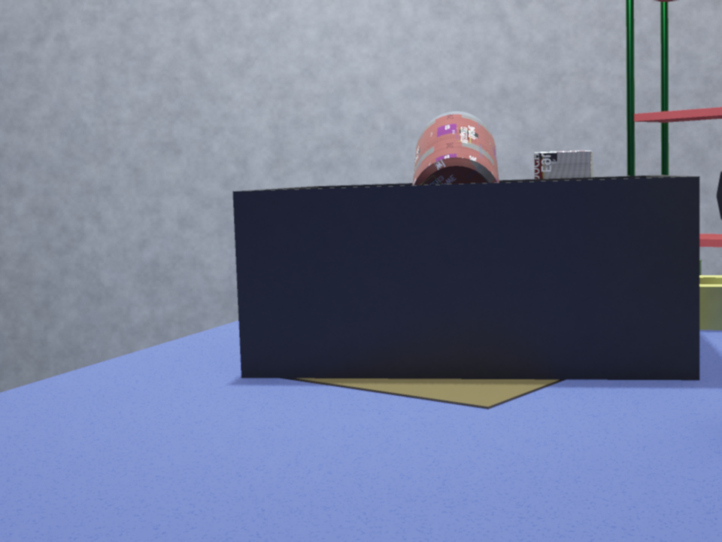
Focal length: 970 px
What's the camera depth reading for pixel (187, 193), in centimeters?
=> 354.6 centimetres
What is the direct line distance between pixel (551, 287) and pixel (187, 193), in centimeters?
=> 285.3 centimetres
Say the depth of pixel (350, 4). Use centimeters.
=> 348.2 centimetres
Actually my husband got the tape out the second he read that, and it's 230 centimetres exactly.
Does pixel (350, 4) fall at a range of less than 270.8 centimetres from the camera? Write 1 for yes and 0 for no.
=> 1
